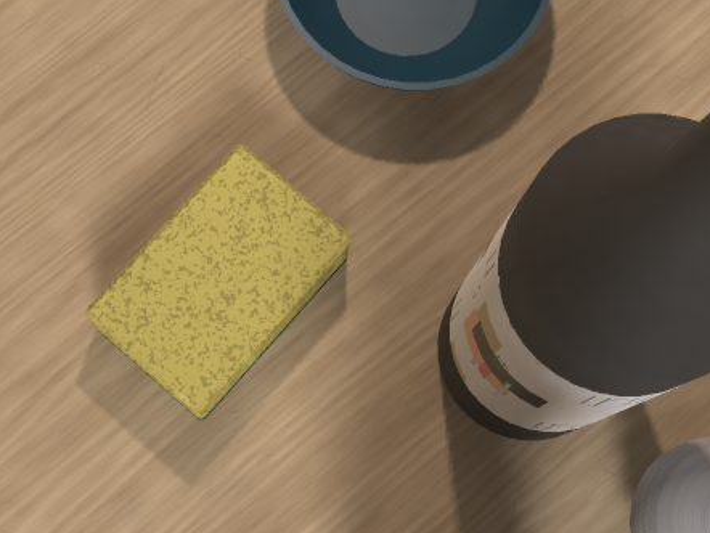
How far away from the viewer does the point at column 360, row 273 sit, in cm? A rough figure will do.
Roughly 55 cm
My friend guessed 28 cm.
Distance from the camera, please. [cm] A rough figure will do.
Roughly 55 cm
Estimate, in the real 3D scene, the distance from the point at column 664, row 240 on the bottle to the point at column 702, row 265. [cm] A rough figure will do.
Roughly 1 cm
